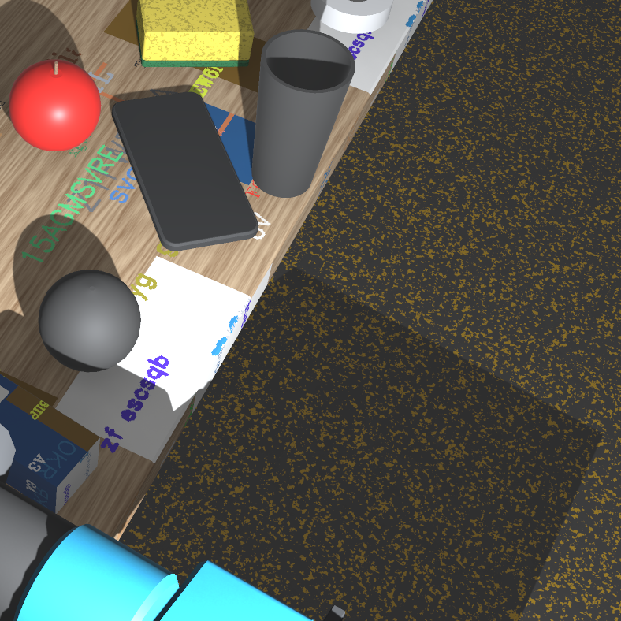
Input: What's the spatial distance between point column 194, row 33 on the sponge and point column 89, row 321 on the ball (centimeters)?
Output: 32 centimeters
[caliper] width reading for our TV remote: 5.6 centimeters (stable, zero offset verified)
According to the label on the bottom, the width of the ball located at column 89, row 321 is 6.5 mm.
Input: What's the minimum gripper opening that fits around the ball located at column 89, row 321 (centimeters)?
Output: I think there's been a mix-up: it looks like 6.5 centimeters, not 6.5 mm.
